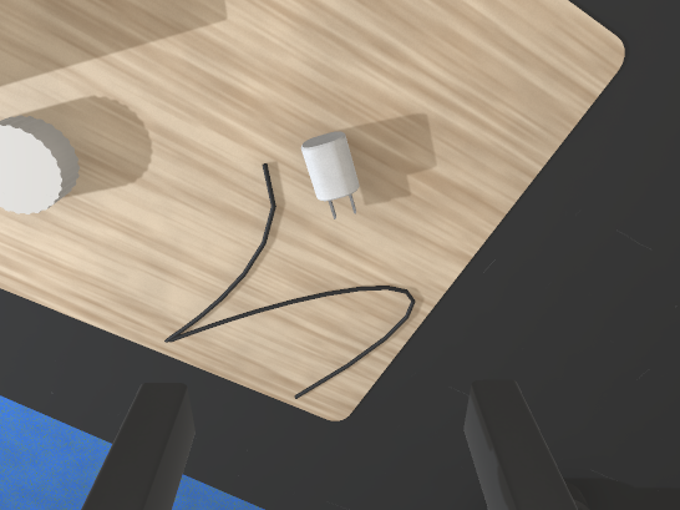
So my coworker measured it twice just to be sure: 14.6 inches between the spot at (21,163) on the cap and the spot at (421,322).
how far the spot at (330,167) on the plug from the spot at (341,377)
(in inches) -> 9.5
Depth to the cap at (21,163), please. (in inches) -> 15
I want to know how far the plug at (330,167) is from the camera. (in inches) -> 15.1
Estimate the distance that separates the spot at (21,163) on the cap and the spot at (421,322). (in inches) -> 14.6
